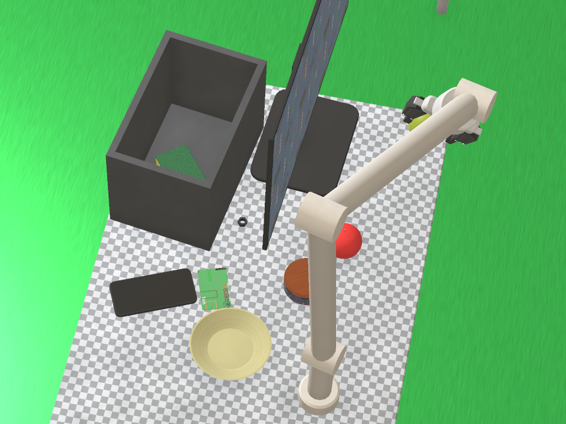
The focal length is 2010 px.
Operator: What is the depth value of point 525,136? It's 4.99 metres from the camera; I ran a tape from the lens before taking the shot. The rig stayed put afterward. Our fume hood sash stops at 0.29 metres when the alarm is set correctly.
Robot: 4.99 metres
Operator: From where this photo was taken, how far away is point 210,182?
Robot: 3.57 metres
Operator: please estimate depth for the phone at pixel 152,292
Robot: 3.7 metres
